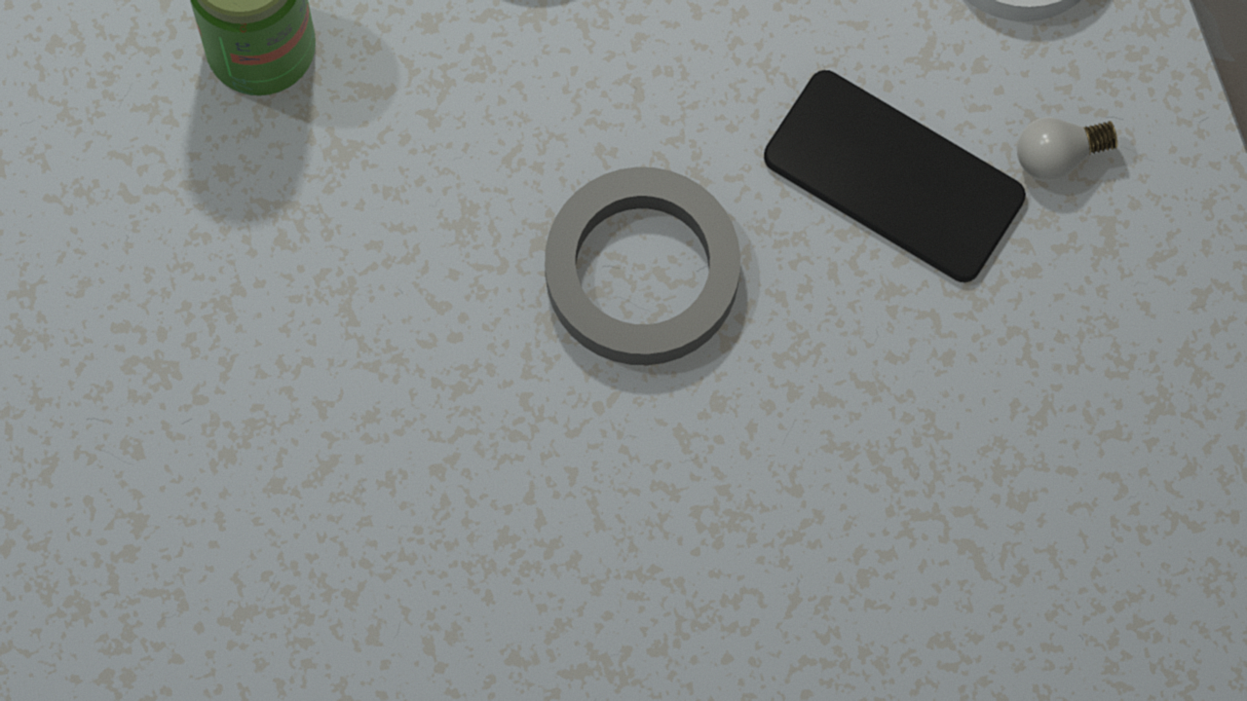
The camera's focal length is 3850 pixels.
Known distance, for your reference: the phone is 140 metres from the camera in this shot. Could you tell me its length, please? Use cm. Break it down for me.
140 metres can't be right, so I'll go by the picture.
Depth ≈ 219.6 cm
Endpoints: (788, 112), (1001, 239)
Apparent size = √((1001 - 788)² + (239 - 112)²) = 248 px
Real size = depth · apparent size / focal length = 219.6 · 248 / 3850 = 14.1 cm
